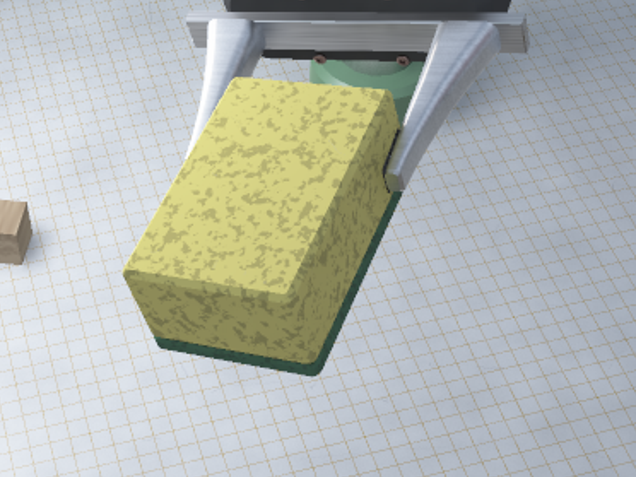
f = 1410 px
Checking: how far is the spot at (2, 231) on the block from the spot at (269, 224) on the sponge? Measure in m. roughly 0.35 meters
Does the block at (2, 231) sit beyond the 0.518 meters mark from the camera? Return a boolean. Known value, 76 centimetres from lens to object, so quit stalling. true
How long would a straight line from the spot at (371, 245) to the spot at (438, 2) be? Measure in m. roughly 0.098 meters
